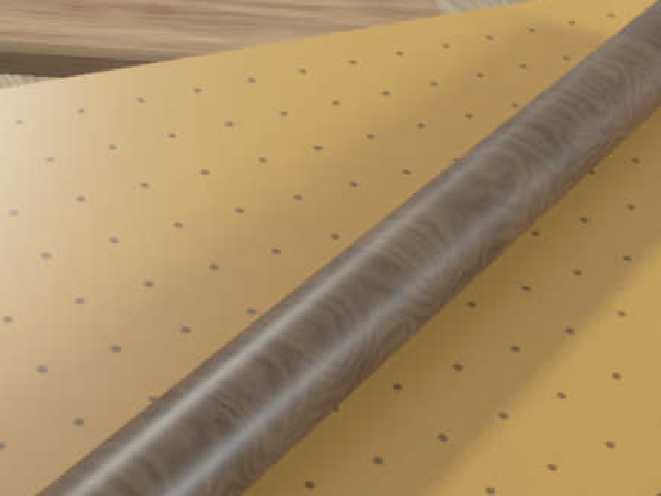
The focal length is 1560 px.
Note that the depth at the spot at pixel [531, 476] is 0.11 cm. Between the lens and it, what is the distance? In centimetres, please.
I think there's been a mix-up: it looks like 33.3 cm, not 0.11 cm.

